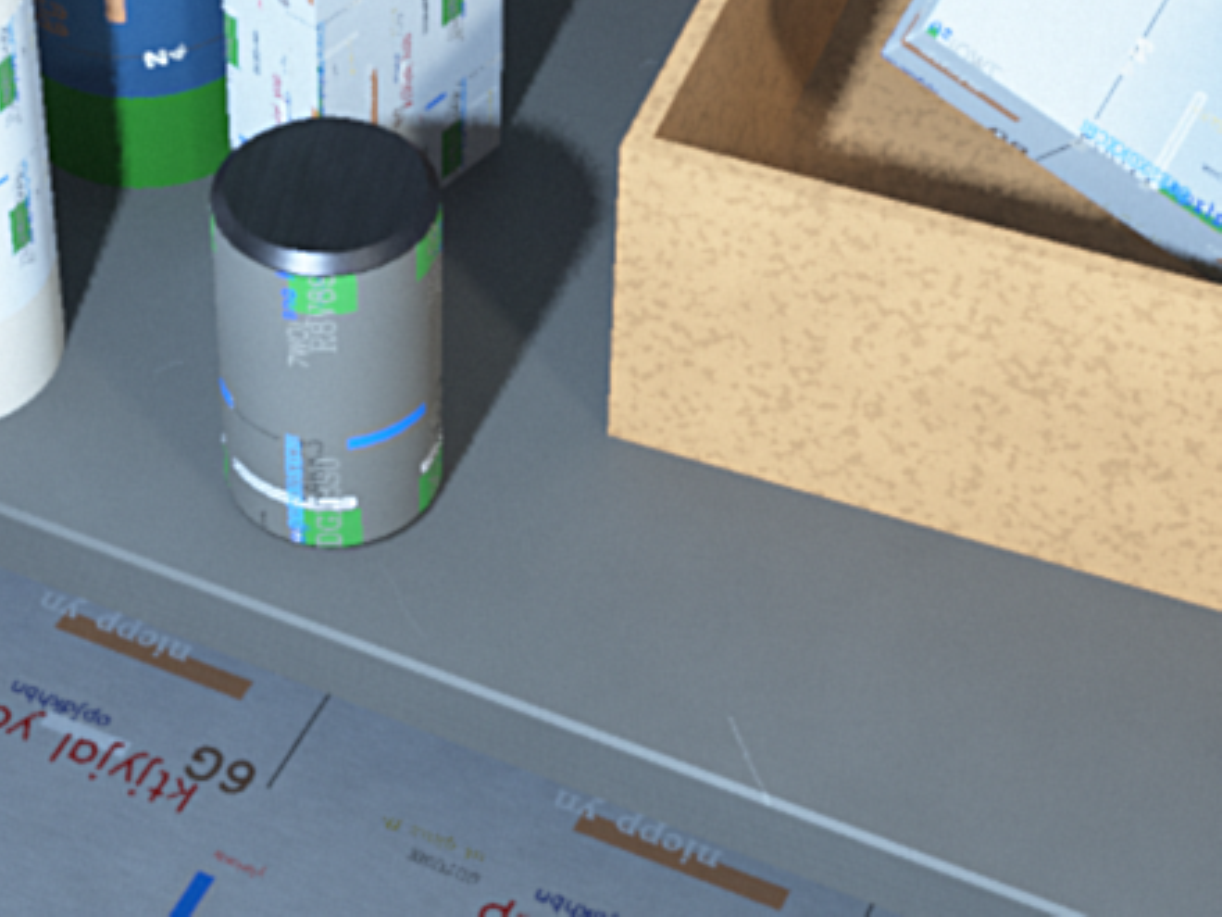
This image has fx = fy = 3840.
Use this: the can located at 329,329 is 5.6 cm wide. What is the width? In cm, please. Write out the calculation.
Physical size ≈ 5.6 cm (as stated)
Answer: 5.6 cm
